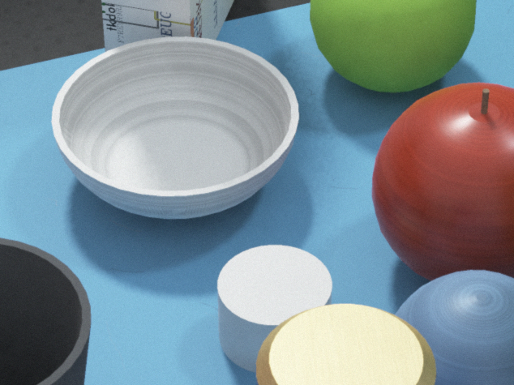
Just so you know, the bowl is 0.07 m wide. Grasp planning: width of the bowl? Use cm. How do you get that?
Physical size ≈ 7.0 cm (as stated)
No estimate is needed, so the answer is 7.0 cm.
